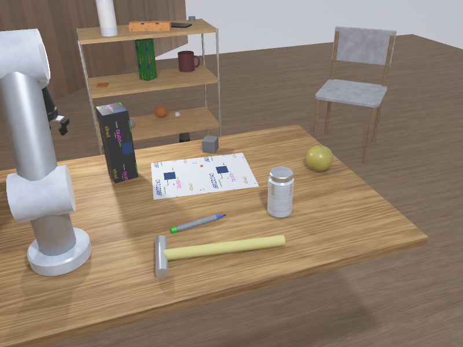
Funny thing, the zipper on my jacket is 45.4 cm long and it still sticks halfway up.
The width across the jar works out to 5.9 cm.
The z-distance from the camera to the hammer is 90.7 cm.
